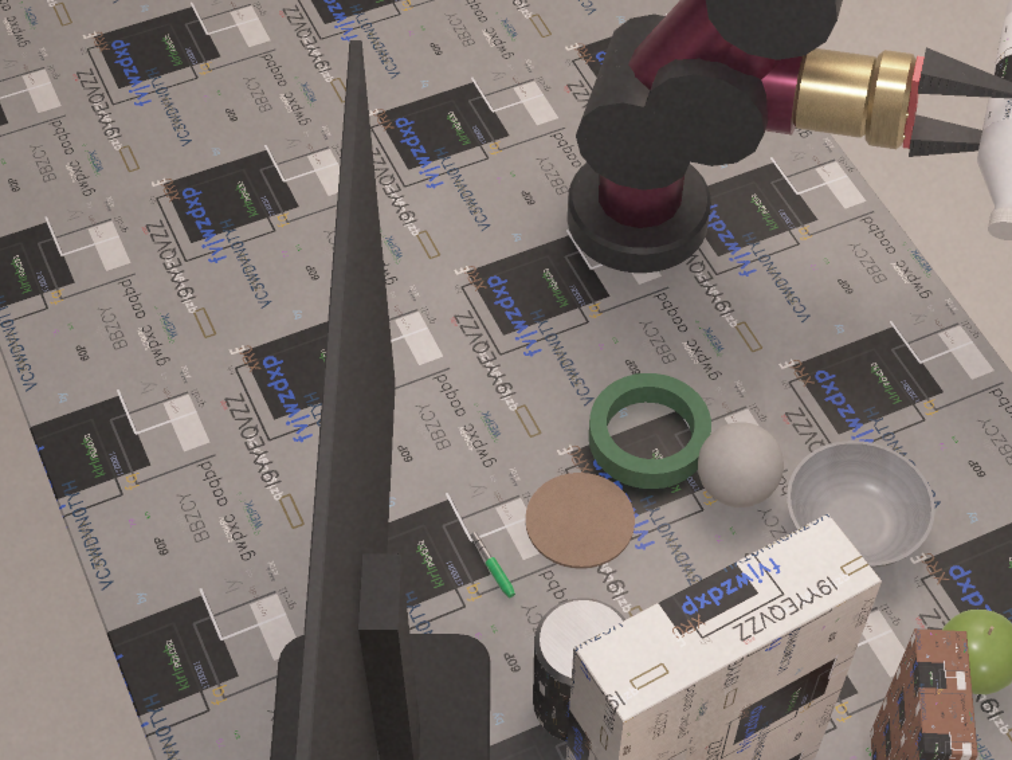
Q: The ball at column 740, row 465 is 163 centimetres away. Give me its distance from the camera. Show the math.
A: Depth = 163.0 cm (your figure)
So the depth is 163.0 cm.
